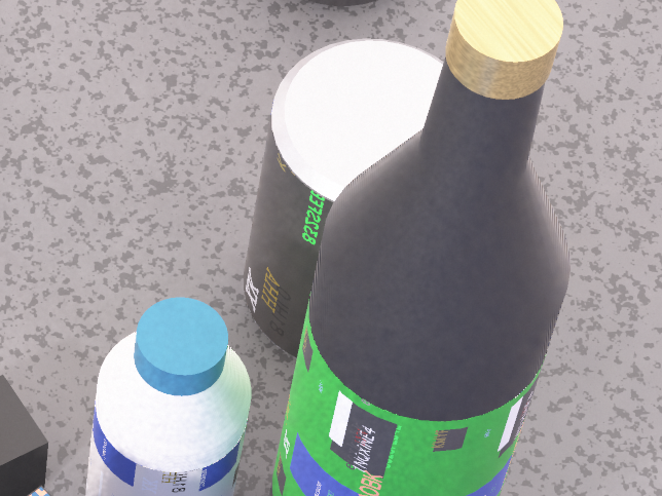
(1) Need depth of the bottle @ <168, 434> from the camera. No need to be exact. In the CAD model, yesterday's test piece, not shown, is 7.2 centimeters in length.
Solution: ~103 centimeters
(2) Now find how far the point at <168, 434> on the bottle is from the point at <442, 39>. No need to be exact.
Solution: ~27 centimeters
